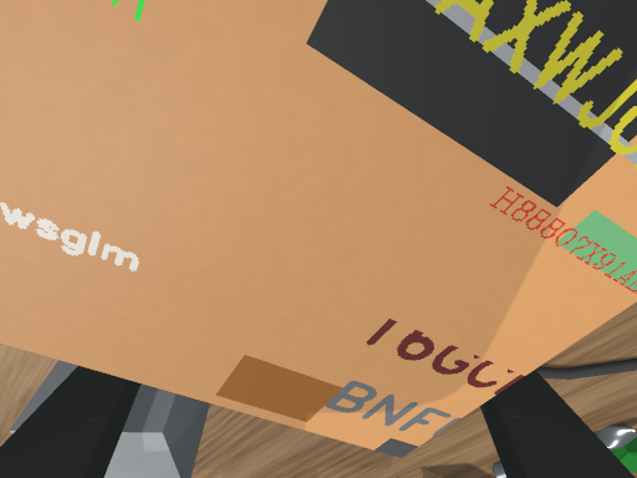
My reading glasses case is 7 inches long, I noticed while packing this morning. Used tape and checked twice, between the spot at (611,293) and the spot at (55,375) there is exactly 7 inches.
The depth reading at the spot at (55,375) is 6 inches.
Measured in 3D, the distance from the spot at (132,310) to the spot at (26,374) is 9 inches.
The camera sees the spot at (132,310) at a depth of 1 inch.
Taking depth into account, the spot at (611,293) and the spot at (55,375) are 7 inches apart.
